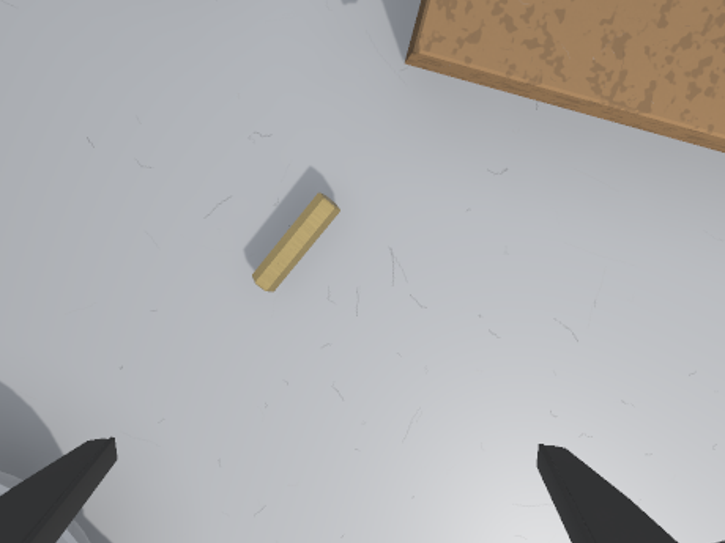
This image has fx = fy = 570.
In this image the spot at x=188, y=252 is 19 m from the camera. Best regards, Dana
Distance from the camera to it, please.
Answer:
About 19.1 centimetres, going by the photo. Is 19 m a typo?
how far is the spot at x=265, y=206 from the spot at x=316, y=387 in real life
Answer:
6.6 centimetres or so.
